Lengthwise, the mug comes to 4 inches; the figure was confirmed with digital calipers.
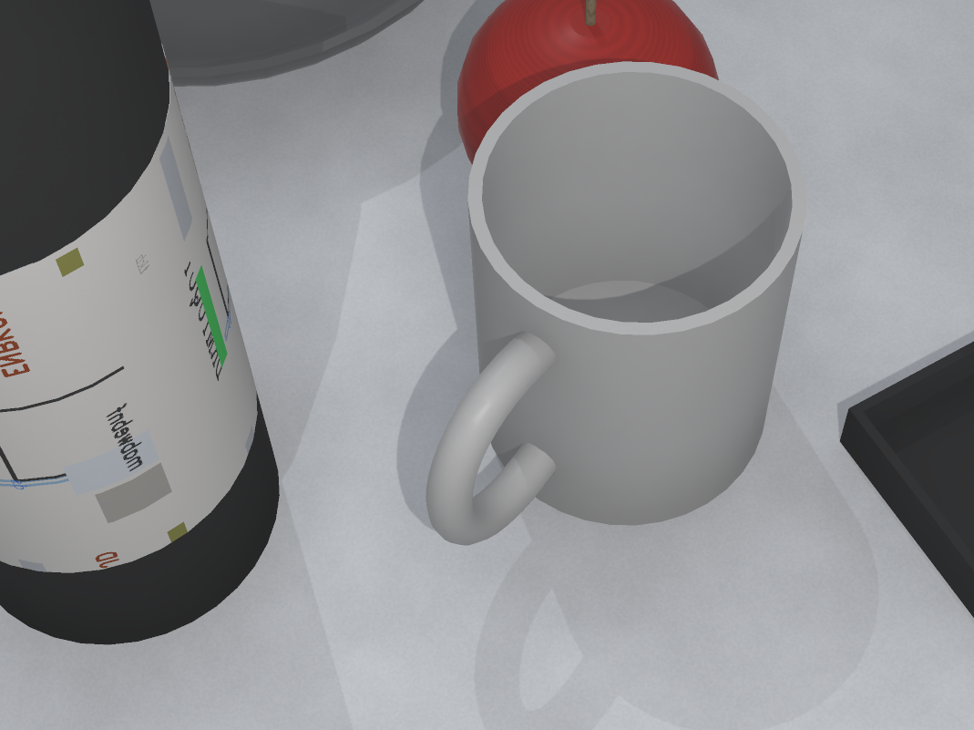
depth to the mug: 17 inches
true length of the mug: 4 inches
